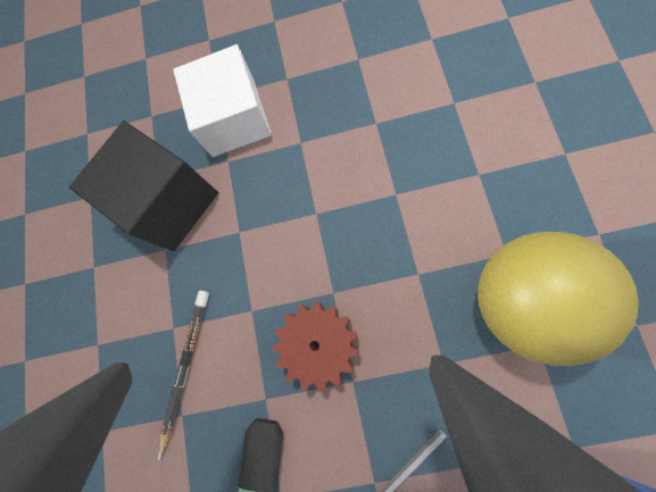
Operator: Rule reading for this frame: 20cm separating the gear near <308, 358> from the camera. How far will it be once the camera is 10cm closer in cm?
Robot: That comes to 10cm.
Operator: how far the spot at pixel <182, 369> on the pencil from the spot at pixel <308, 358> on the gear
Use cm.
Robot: The straight-line distance between the spot at pixel <182, 369> on the pencil and the spot at pixel <308, 358> on the gear is 8cm.
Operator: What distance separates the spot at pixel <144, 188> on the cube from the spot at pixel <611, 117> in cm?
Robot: A straight line from the spot at pixel <144, 188> on the cube to the spot at pixel <611, 117> would be 29cm long.
